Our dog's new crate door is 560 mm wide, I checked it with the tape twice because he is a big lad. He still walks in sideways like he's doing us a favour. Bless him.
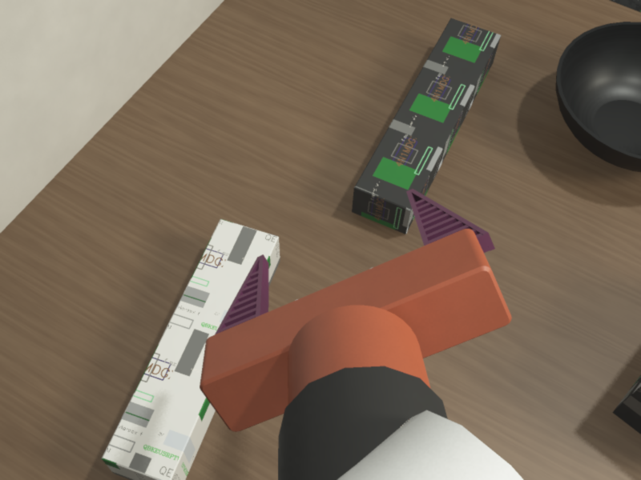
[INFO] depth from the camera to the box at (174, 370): 503 mm
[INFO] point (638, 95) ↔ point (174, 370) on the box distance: 463 mm
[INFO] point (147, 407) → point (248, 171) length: 223 mm
